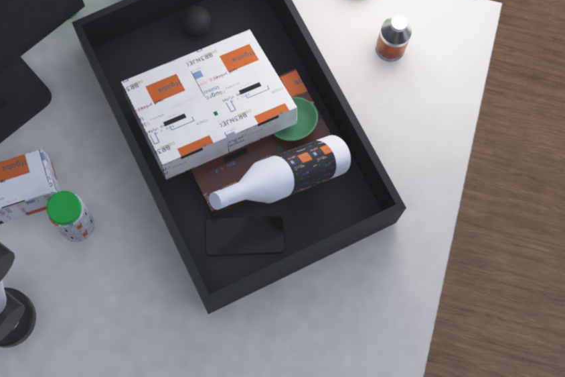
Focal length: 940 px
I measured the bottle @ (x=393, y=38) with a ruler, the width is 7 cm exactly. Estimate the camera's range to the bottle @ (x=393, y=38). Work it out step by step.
Actual size = 7.0 cm, as given
Opposite edges: (379, 33), (407, 42)
Size in pixels = sqrt((407 - 379)^2 + (42 - 33)^2) = 29 px
Distance = focal length * actual size / size in pixels = 940 * 7.0 / 29 = 226.9 cm
